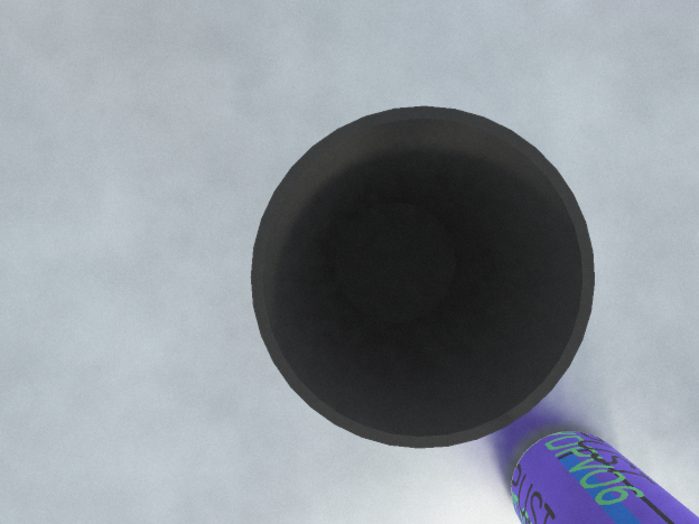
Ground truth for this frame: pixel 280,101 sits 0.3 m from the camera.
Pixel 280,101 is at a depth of 0.3 m.
